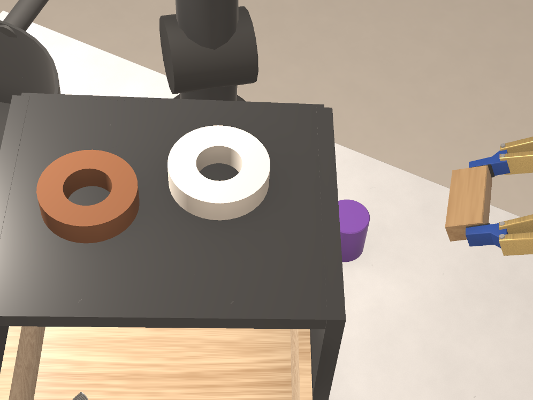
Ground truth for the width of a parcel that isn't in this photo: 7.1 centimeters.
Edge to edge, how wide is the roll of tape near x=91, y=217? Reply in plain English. roughly 6.4 centimeters
